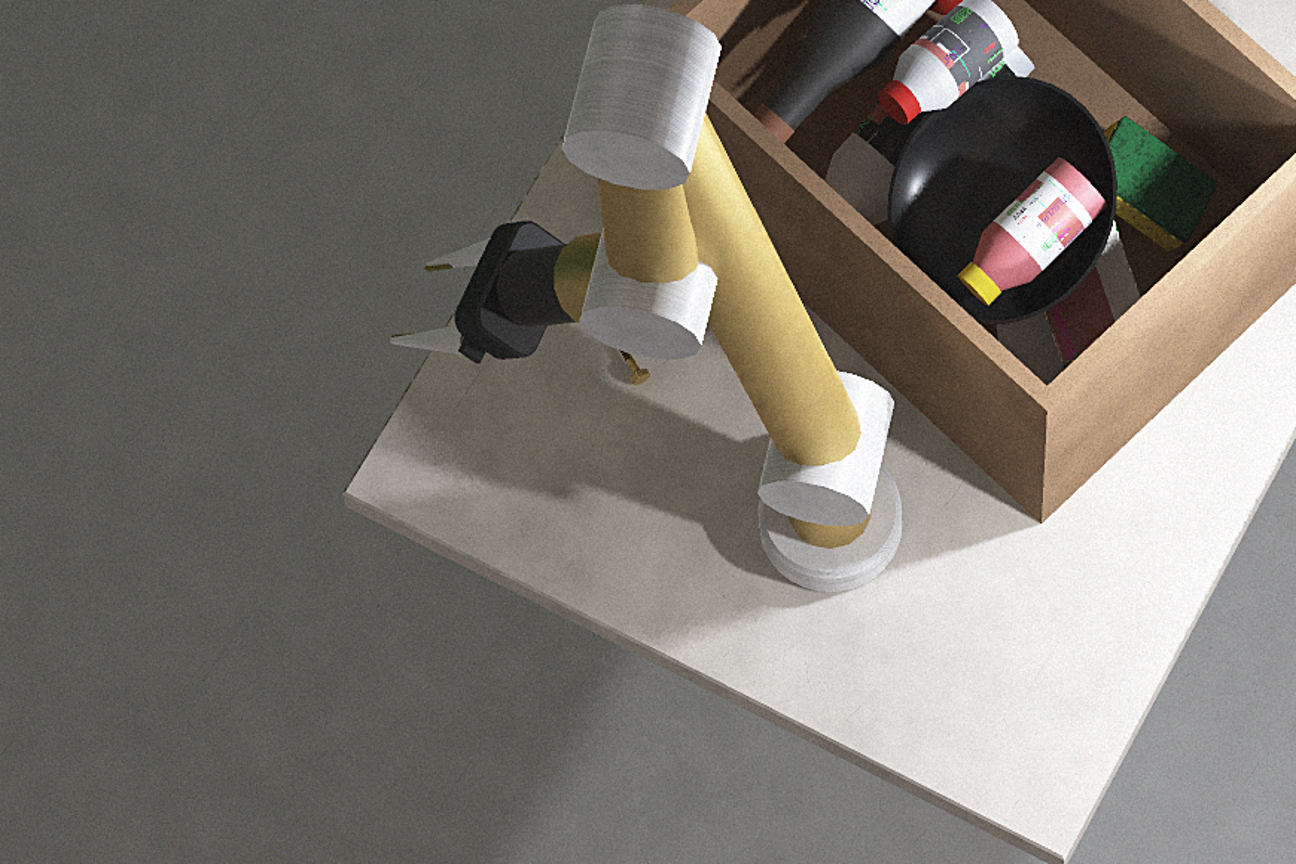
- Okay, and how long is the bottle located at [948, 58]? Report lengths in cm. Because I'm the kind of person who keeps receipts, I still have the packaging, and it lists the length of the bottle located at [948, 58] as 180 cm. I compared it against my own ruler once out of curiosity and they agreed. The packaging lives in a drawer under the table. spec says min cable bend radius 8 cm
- Roughly 11 cm. The 180 cm figure must have the wrong number or unit.
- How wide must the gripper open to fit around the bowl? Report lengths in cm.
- 17 cm
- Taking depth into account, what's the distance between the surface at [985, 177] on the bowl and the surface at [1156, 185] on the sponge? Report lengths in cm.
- 13 cm
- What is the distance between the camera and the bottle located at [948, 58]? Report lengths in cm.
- 356 cm
